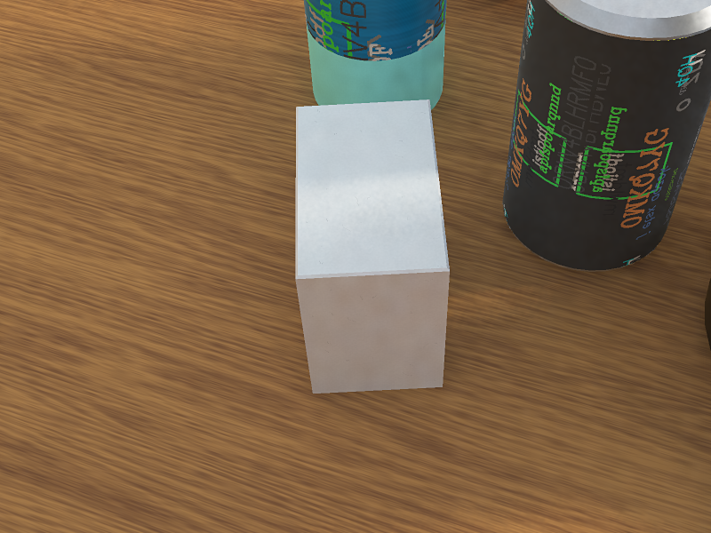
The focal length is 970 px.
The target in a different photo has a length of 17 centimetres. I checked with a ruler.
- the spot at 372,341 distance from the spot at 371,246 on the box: 4 centimetres
